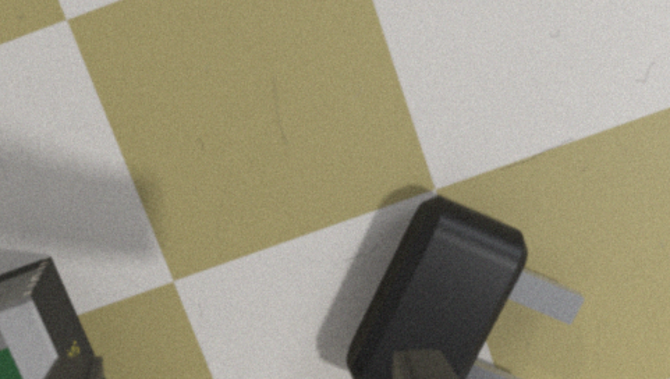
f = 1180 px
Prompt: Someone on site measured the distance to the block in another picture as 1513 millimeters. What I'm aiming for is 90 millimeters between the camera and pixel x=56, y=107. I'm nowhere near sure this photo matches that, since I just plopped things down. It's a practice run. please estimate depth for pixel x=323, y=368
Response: 252 millimeters

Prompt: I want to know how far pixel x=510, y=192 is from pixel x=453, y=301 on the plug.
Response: 27 millimeters

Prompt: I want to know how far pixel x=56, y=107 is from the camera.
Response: 234 millimeters

